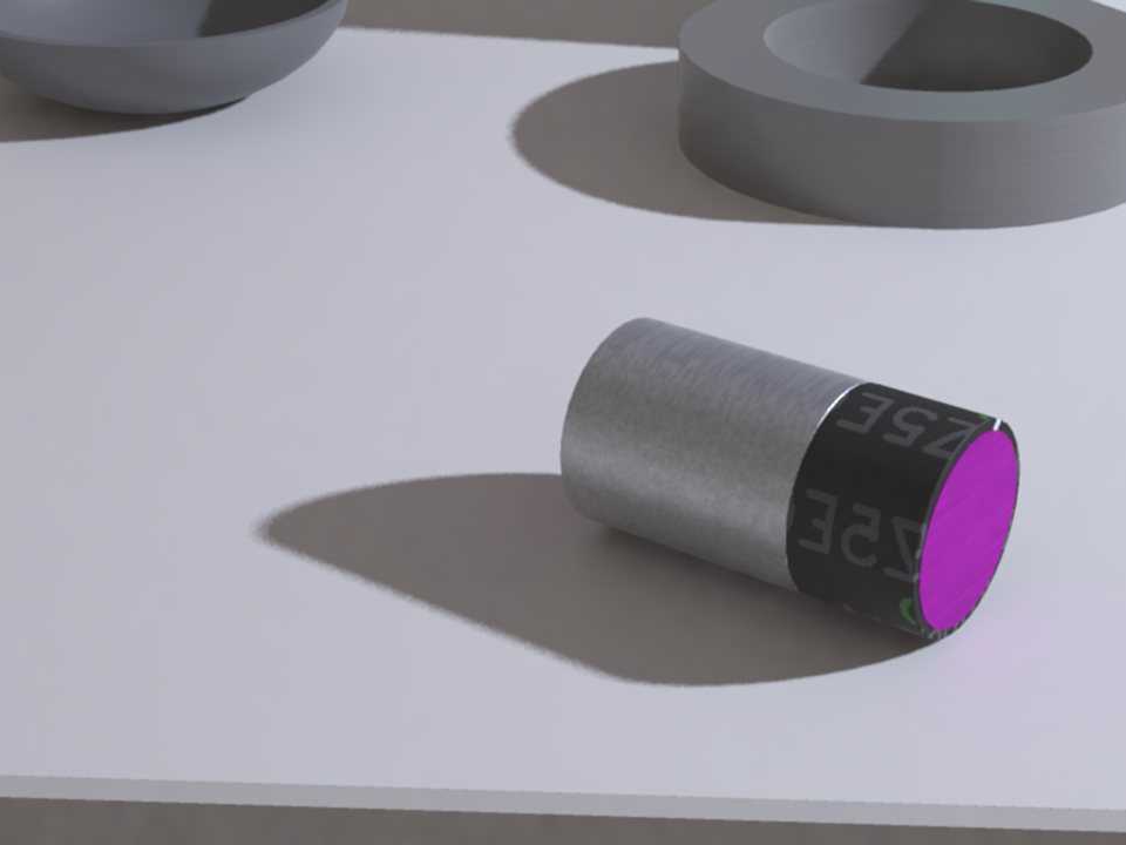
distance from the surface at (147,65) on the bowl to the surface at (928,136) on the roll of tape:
17.7 centimeters
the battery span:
6.8 centimeters
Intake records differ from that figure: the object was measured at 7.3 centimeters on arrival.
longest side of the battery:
7.3 centimeters
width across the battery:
3.4 centimeters
